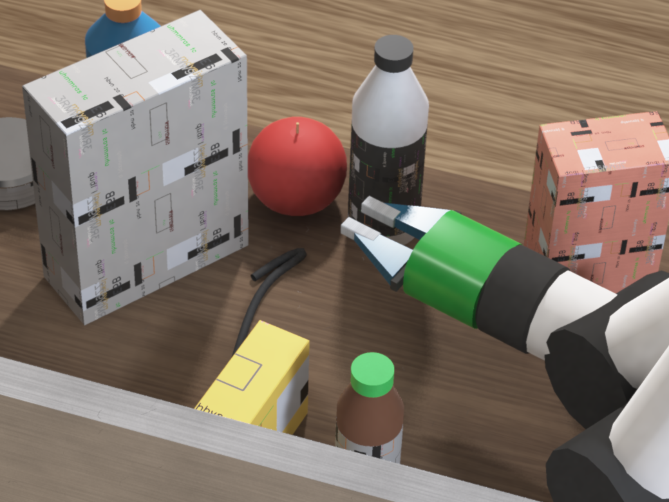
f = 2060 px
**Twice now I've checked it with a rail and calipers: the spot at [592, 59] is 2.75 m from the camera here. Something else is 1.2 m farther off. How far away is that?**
3.95 m.

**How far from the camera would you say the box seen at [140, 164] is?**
Approx. 1.38 m.

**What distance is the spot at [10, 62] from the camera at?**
Approx. 2.72 m.

